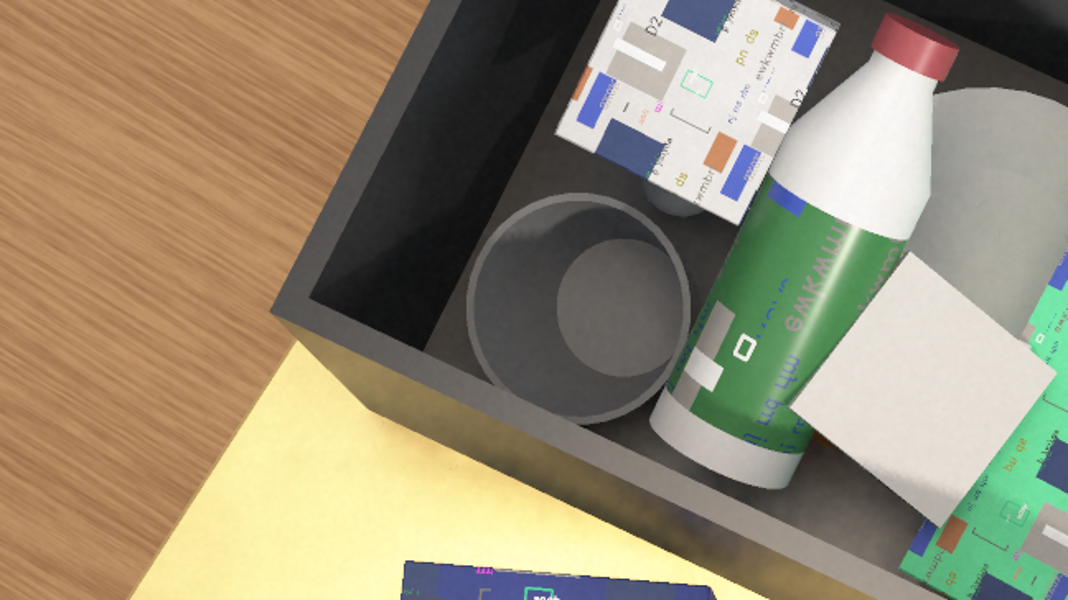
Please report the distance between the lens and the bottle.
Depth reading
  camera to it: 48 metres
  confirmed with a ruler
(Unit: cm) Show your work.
48 metres can't be right, so I'll go by the picture.
Real size ≈ 5.5 cm
Edges: (748, 213), (884, 280)
Apparent size = √((884 - 748)² + (280 - 213)²) = 152 px
Focal length ≈ 3020 px
Depth = focal length · real size / apparent size = 3020 · 5.5 / 152 = 109.3 cm
